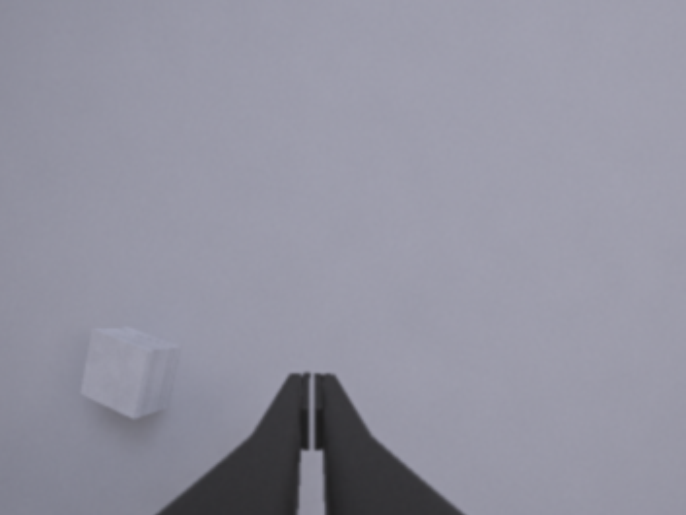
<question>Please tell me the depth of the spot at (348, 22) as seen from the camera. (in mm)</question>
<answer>202 millimeters.</answer>
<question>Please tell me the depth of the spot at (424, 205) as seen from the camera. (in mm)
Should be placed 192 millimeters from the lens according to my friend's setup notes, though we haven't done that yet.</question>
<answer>186 millimeters.</answer>
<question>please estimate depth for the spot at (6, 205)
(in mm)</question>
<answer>218 millimeters.</answer>
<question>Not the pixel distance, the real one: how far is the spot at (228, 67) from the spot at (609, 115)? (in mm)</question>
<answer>187 millimeters.</answer>
